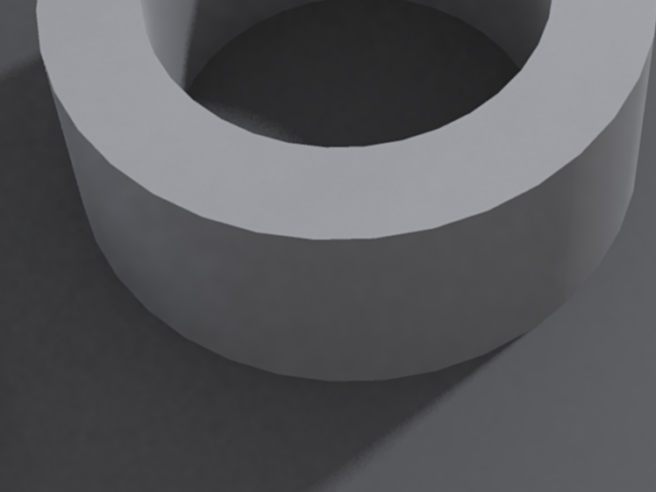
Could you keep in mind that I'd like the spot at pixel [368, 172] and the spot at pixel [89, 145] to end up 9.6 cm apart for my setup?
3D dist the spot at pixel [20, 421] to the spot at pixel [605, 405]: 10.9 cm
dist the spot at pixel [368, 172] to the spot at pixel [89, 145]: 5 cm
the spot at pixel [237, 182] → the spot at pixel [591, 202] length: 6.6 cm
